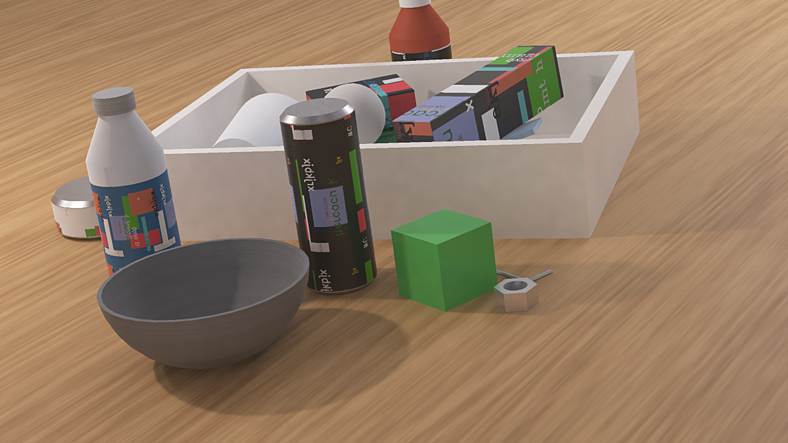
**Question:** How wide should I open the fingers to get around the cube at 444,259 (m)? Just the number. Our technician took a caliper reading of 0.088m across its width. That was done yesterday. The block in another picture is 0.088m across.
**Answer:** 0.088

